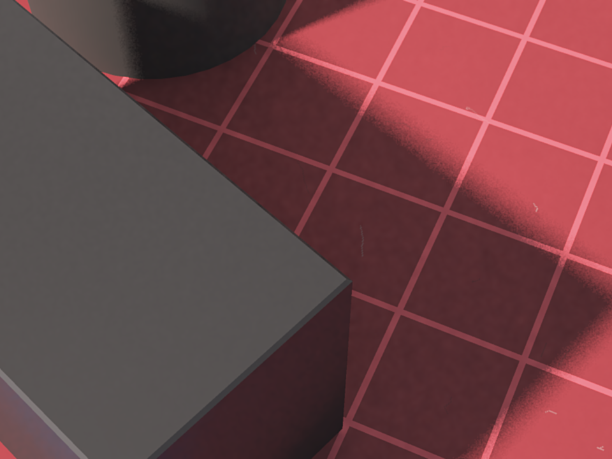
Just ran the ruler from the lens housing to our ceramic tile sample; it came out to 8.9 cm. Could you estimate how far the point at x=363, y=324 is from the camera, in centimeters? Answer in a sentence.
The z-distance from the camera to the point at x=363, y=324 is 29.3 cm.

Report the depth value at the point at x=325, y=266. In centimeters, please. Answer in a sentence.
The camera is separated from the point at x=325, y=266 by 22.2 cm.

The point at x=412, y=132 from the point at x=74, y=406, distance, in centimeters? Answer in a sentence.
Measured in 3D, the distance from the point at x=412, y=132 to the point at x=74, y=406 is 14.5 cm.

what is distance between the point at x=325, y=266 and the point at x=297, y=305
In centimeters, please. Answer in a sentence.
Measured in 3D, the distance from the point at x=325, y=266 to the point at x=297, y=305 is 1 cm.

